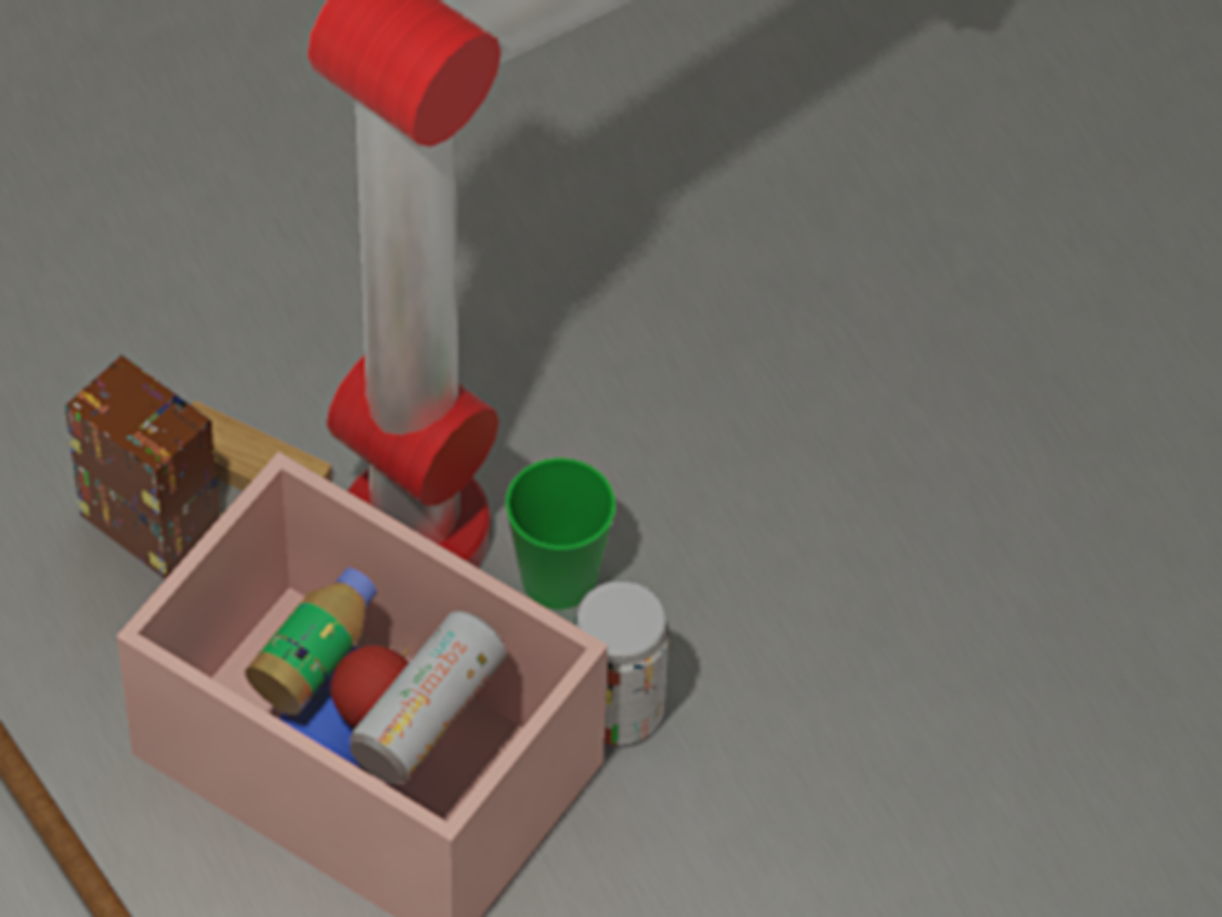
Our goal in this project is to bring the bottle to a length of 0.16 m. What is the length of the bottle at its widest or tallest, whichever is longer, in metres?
0.12 m end to end.
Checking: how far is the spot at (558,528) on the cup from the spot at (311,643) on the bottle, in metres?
About 0.29 m apart.
